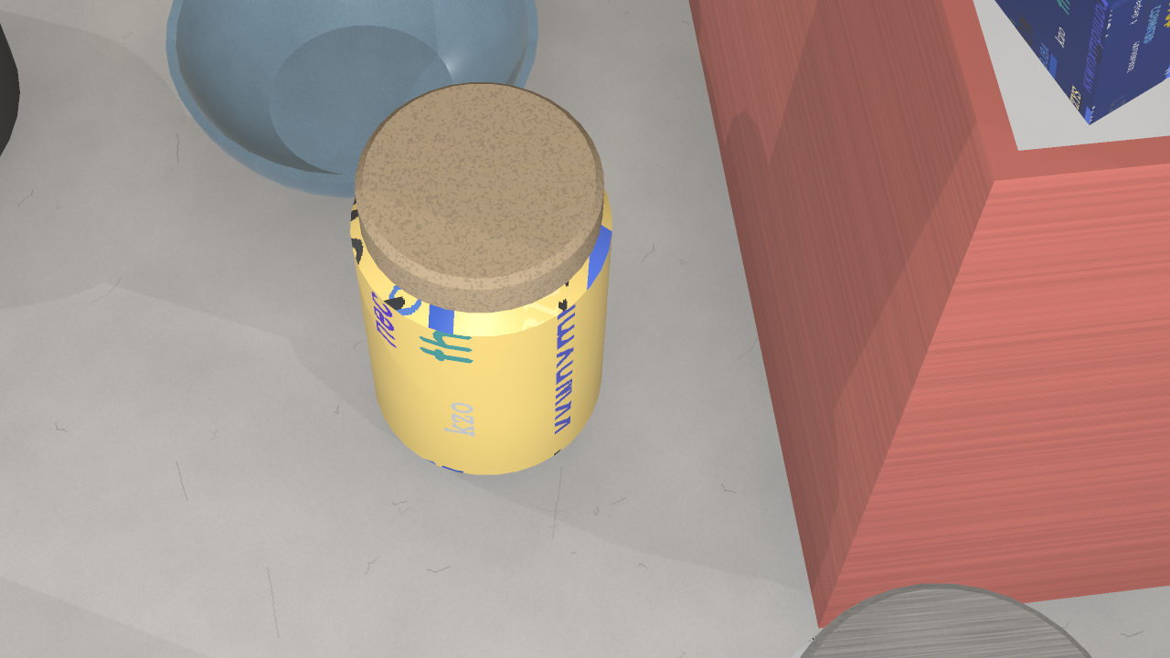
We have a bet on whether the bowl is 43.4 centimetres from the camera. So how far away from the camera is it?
58.9 centimetres.
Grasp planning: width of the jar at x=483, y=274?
6.4 centimetres.
